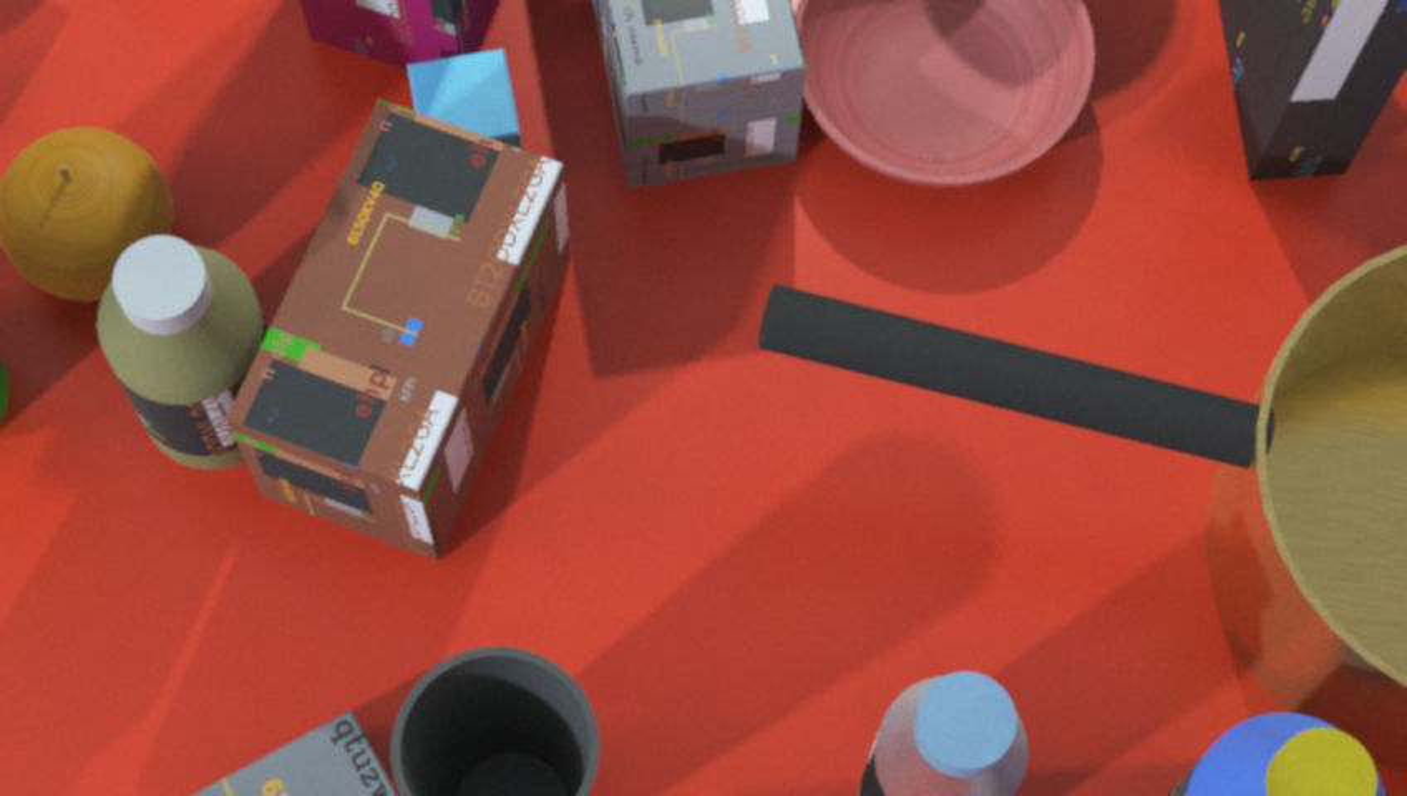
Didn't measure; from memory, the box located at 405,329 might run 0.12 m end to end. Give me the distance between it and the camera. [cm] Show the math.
Real span ≈ 14.8 cm
Edge pixels: (320, 517), (485, 138)
Span in the image = √((485 - 320)² + (517 - 138)²) = 413 px
Focal length ≈ 2560 px
Distance from the camera = focal length · real span / span in the image = 2560 · 14.8 / 413 = 91.7 cm
